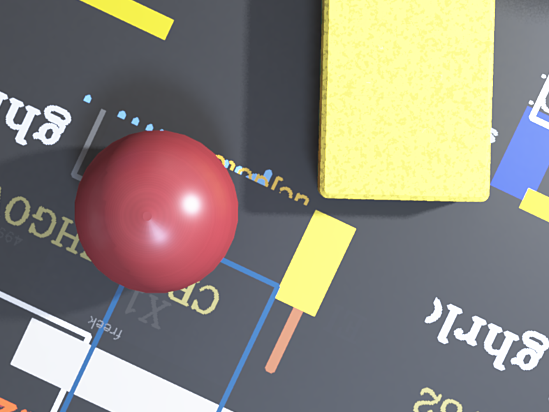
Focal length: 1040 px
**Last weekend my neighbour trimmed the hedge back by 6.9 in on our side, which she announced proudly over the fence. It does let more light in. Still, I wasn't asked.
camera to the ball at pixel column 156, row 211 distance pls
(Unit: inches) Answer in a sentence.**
The ball at pixel column 156, row 211 is at a depth of 15.5 in.

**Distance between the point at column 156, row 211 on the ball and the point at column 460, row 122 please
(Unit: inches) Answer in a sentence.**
Going straight from the point at column 156, row 211 on the ball to the point at column 460, row 122 covers 5.2 in.

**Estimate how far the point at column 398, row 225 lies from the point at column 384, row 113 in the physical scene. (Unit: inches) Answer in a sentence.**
Taking depth into account, the point at column 384, row 113 and the point at column 398, row 225 are 2.3 in apart.

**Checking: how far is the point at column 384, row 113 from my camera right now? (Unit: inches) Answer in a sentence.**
The distance from the camera to the point at column 384, row 113 is 16.8 in.

